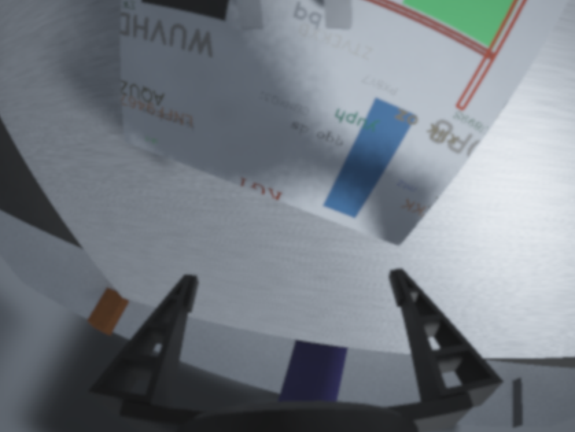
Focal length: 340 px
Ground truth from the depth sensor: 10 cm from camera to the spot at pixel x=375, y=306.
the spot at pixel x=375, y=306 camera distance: 10 cm
